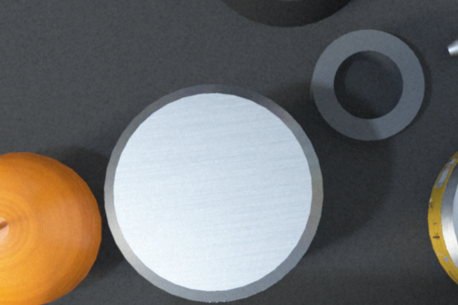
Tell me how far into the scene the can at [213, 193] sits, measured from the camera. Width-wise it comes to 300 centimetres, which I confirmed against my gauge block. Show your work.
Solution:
300 centimetres can't be right, so I'll go by the picture.
Real span ~ 7.3 cm
Edges: (136, 270), (290, 116)
Apparent span = sqrt((290 - 136)**2 + (270 - 116)**2) = 218 px
Focal length ~ 750 px
Distance from the camera = focal length * real span / apparent span = 750 * 7.3 / 218 = 25.1 cm
